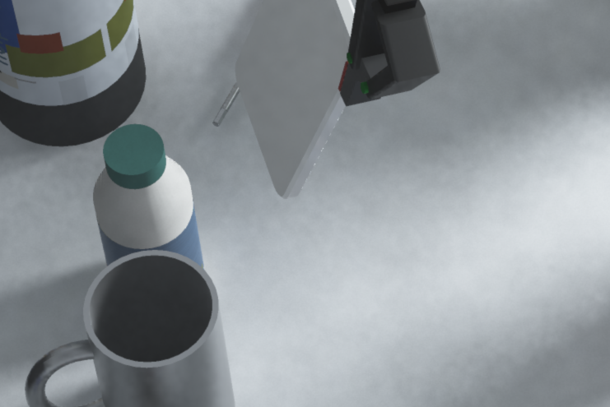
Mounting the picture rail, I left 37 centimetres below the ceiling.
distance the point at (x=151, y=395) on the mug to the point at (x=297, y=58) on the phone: 27 centimetres
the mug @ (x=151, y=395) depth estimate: 146 centimetres
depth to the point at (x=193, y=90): 165 centimetres
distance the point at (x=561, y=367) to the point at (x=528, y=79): 18 centimetres
